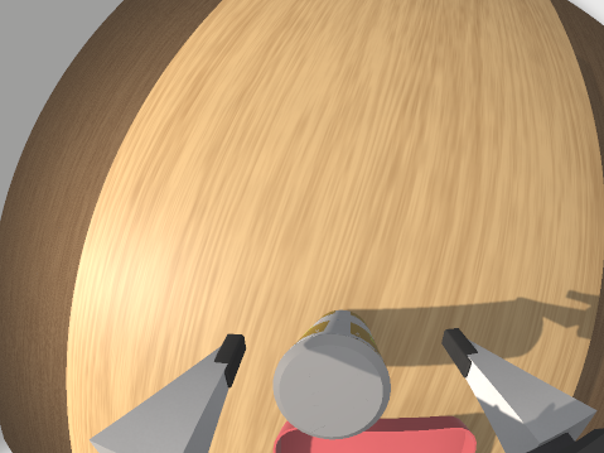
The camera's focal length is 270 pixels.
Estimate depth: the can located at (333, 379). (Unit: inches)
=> 3.9
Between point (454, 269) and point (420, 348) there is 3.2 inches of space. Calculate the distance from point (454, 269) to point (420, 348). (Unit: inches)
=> 3.2
